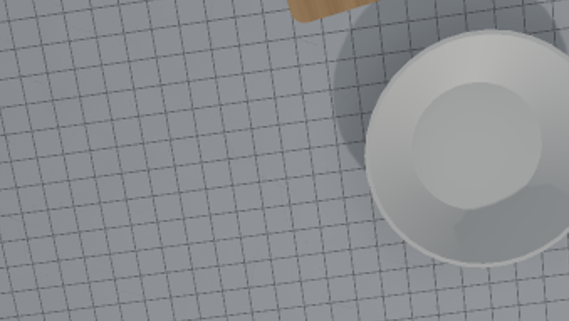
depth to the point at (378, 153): 40 cm
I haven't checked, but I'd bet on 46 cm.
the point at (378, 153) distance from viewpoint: 40 cm
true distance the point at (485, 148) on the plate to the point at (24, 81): 32 cm
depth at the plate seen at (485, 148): 41 cm
